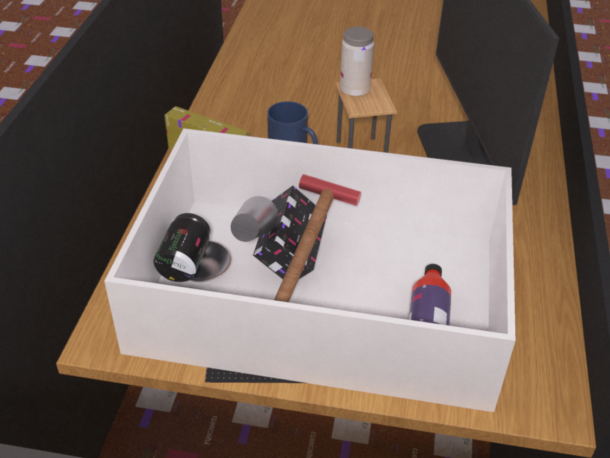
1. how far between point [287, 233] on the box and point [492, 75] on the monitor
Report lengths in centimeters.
Approximately 50.3 cm
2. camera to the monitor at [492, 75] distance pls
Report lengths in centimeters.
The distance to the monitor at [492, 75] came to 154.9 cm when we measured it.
154.9 cm
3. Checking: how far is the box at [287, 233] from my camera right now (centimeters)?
Approximately 141.7 cm
